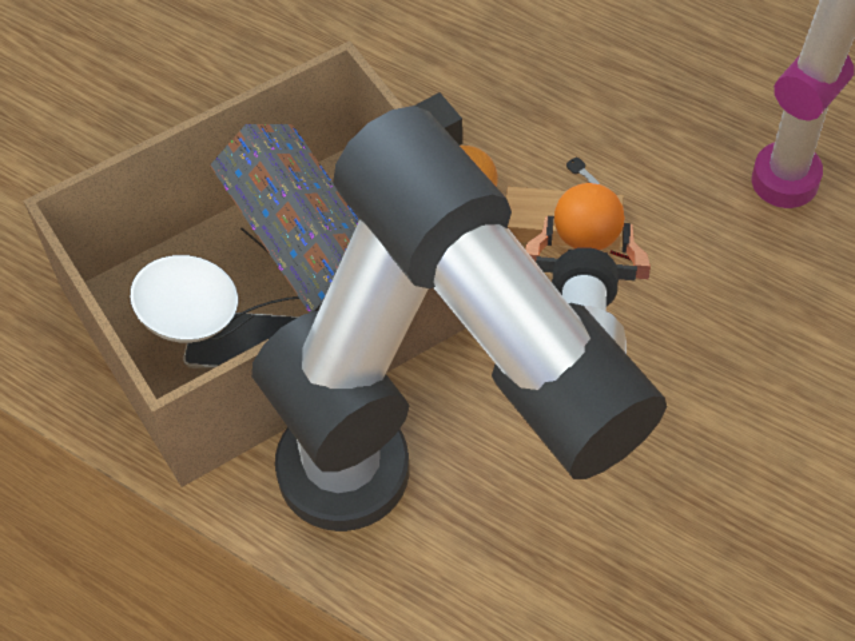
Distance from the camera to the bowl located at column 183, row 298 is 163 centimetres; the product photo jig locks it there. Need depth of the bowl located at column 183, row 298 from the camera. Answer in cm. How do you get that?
Depth ≈ 163.0 cm (given)
No estimate is needed, so the answer is 163.0 cm.
